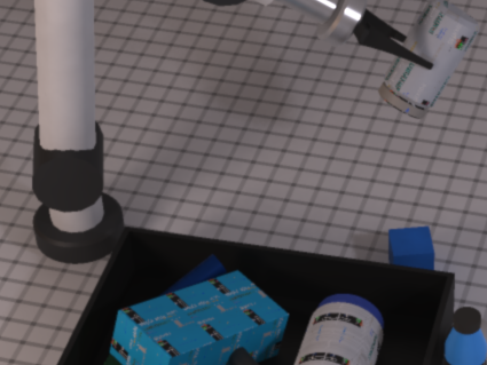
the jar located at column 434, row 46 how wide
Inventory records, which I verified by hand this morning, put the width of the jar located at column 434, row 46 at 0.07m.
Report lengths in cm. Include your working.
True span = 7.0 cm, as given
No estimate is needed, so the answer is 7.0 cm.
